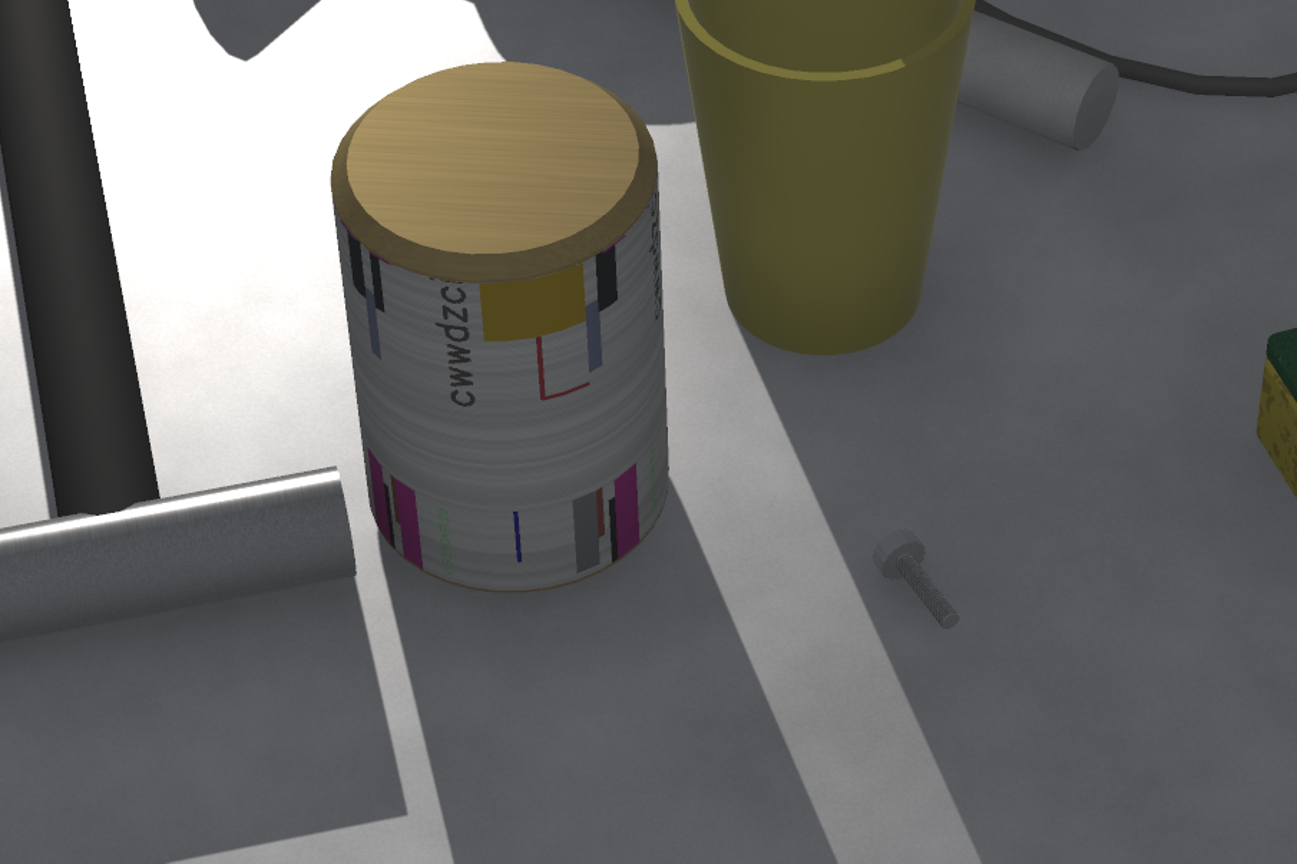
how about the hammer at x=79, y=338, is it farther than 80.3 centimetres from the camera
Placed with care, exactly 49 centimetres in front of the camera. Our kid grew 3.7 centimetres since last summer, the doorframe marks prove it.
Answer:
No
